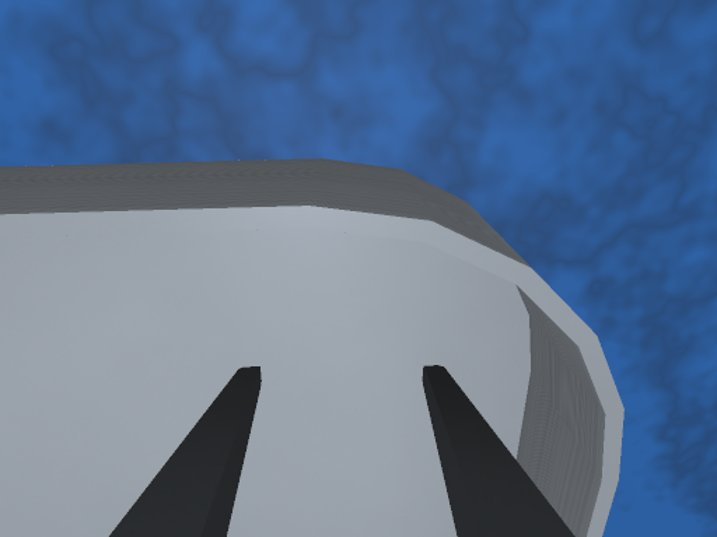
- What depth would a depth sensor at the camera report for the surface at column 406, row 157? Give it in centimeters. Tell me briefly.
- Maybe 9 centimetres.
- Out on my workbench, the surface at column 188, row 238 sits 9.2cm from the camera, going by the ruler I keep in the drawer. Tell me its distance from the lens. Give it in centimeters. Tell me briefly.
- That's 9.2 centimetres.
